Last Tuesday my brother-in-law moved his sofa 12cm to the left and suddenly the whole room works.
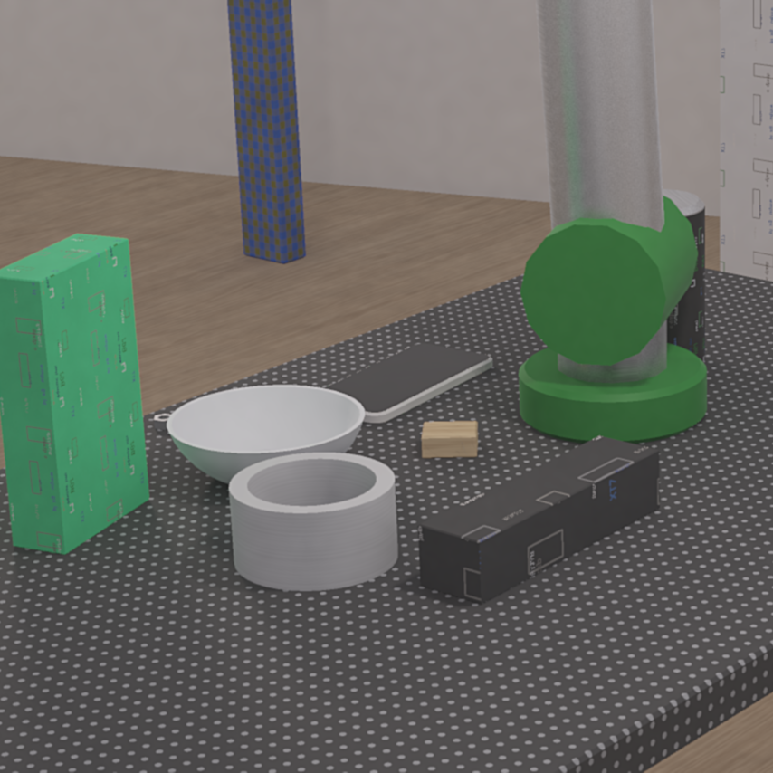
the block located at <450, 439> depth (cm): 162
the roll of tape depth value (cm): 142
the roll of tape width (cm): 9
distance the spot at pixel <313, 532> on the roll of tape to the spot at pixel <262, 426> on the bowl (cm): 24
